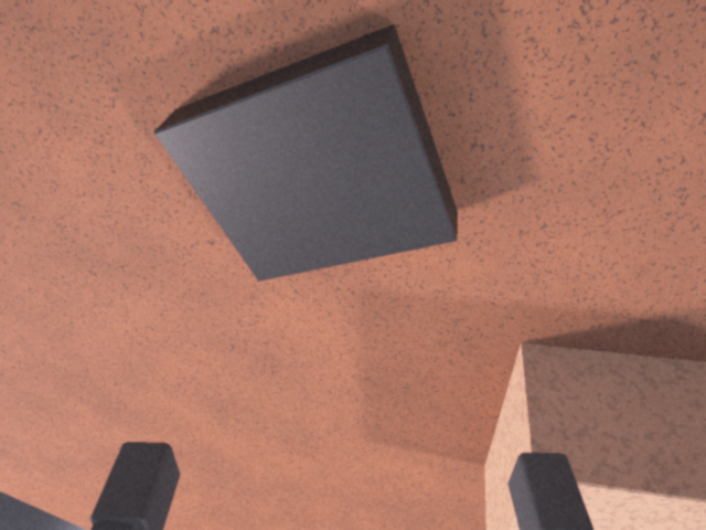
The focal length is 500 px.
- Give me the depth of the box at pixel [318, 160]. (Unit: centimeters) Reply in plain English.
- The camera is 17.5 centimeters from the box at pixel [318, 160].
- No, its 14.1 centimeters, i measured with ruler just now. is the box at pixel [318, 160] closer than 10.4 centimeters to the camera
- no
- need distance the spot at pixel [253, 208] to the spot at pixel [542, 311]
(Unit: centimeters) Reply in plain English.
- Straight line: 11.3 centimeters.
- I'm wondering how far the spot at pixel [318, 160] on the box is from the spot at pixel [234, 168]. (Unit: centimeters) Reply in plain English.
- 2.6 centimeters
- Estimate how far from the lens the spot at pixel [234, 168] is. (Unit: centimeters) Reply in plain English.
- That's 14.8 centimeters.
